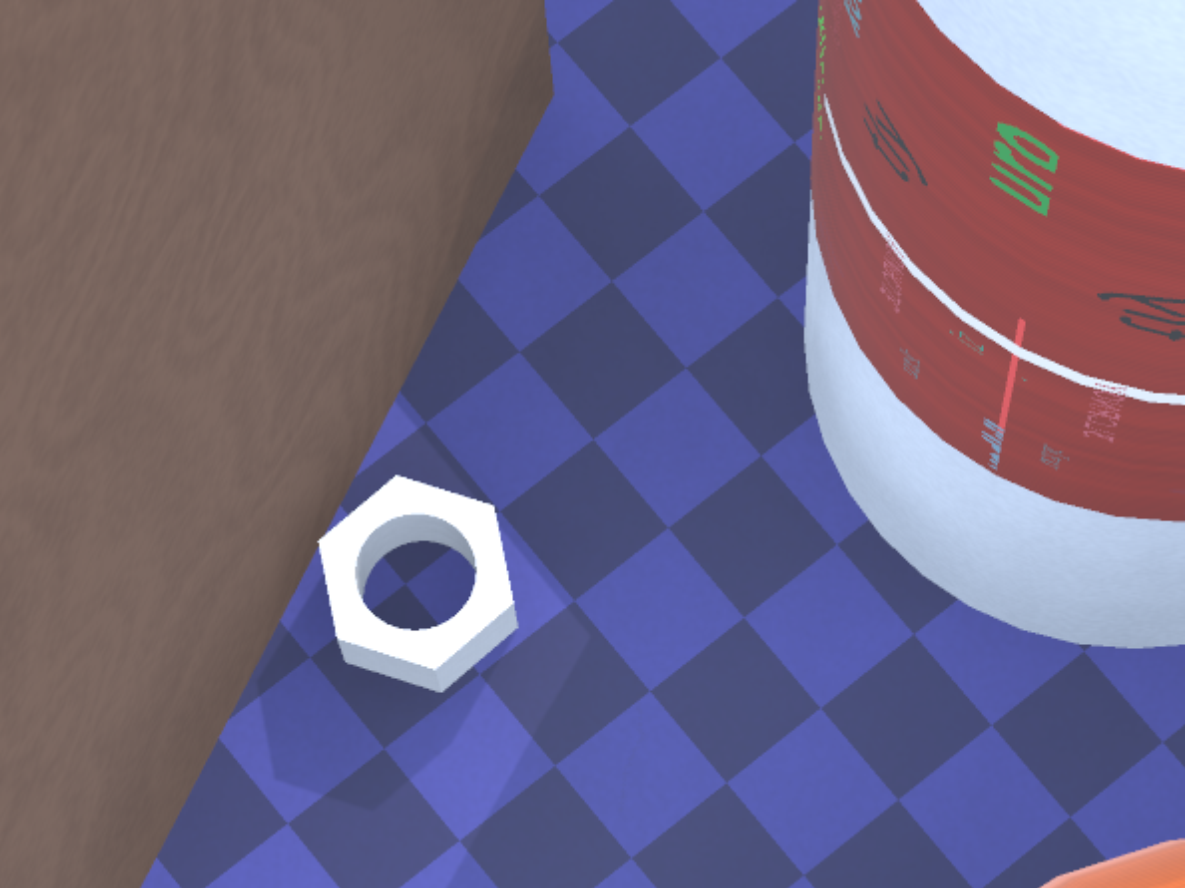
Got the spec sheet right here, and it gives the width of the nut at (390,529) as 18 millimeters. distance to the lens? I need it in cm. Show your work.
Physical size ≈ 1.8 cm, as given
Opposite edges: (329, 601), (505, 566)
Size in the image = √((505 − 329)² + (601 − 566)²) = 179 px
Focal length ≈ 4230 px
Depth = focal length × physical size / size in the image = 4230 × 1.8 / 179 = 42.5 cm
